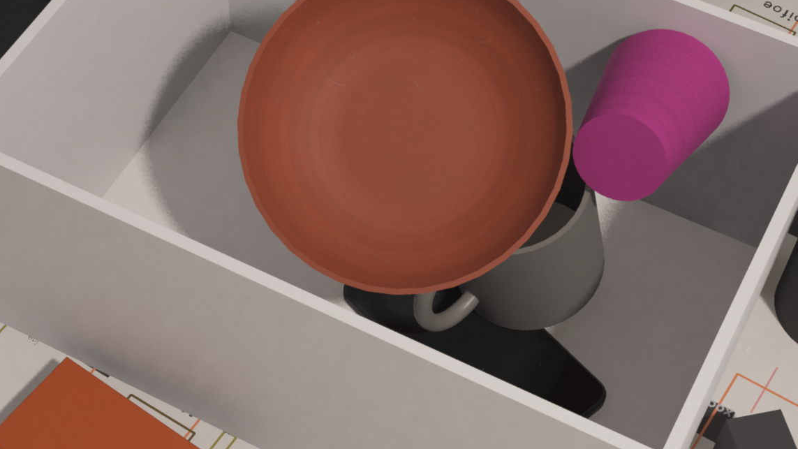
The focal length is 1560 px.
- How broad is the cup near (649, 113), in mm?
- 64 mm
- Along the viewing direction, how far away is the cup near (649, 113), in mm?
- 770 mm
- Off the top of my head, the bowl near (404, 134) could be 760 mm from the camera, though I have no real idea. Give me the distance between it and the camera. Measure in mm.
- 817 mm
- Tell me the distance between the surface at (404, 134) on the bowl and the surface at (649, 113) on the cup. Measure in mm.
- 128 mm
